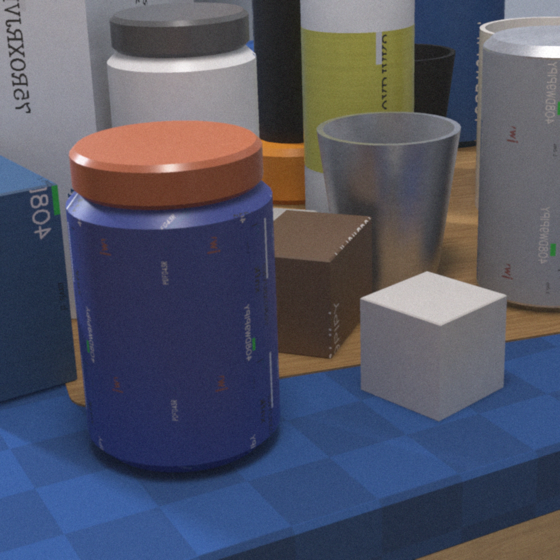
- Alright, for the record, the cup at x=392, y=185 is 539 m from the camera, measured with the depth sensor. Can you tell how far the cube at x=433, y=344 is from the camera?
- 439 mm
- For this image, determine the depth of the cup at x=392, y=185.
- That 539 m doesn't fit this picture. I'd estimate 539 mm.
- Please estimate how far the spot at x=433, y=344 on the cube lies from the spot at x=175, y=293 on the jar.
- 107 mm
